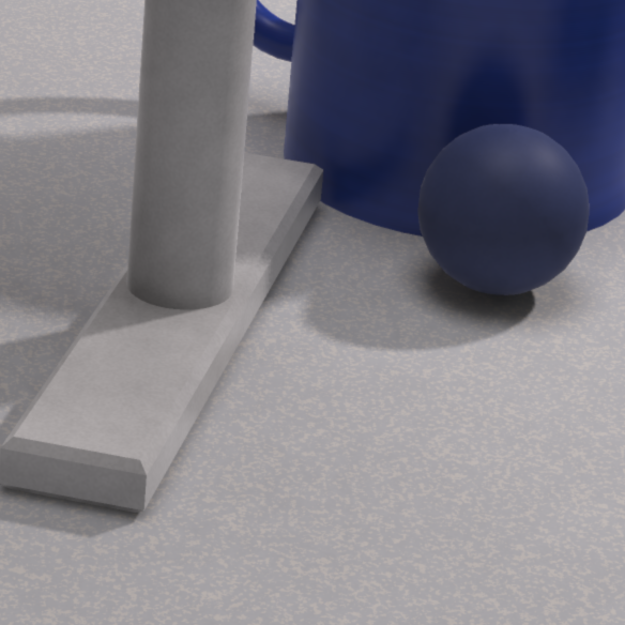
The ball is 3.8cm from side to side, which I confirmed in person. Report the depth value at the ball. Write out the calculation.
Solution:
True span ≈ 3.8 cm (from the question)
Edges: (425, 240), (582, 177)
Span in pixels = sqrt((582 - 425)^2 + (240 - 177)^2) = 169 px
Focal length ≈ 2880 px
Distance = focal length * true span / span in pixels = 2880 * 3.8 / 169 = 64.8 cm
